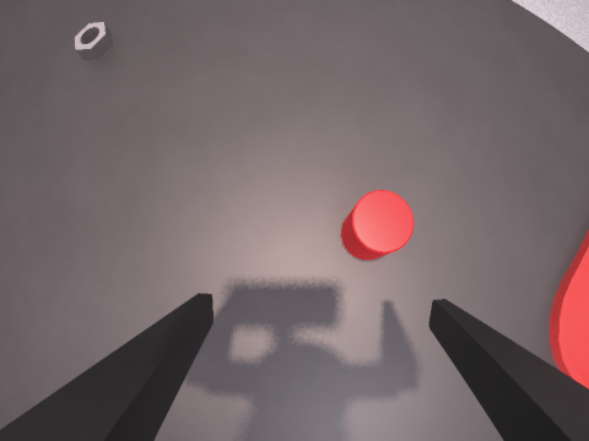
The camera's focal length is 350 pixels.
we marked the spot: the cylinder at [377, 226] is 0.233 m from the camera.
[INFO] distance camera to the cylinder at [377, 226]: 0.233 m
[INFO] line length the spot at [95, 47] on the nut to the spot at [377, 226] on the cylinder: 0.349 m
